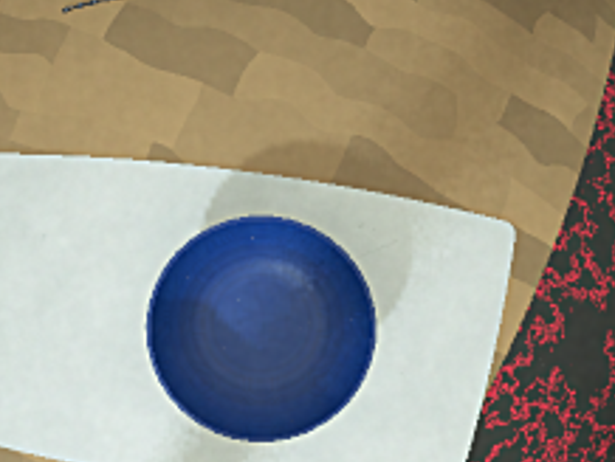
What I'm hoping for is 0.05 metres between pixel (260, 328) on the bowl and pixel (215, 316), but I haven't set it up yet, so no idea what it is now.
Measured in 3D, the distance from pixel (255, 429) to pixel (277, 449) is 0.05 metres.
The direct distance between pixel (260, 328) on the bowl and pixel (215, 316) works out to 0.03 metres.
